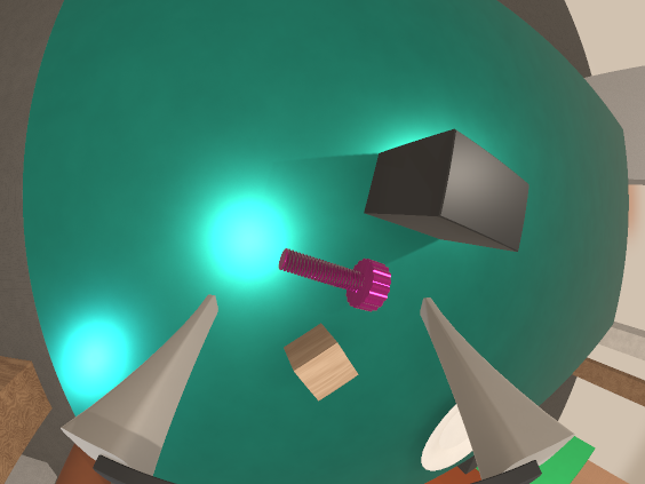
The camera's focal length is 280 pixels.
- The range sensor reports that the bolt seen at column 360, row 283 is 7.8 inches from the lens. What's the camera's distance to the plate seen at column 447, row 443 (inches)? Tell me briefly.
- 12 inches.
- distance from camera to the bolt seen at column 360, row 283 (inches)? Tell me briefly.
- No need to estimate: it's 7.8 inches.
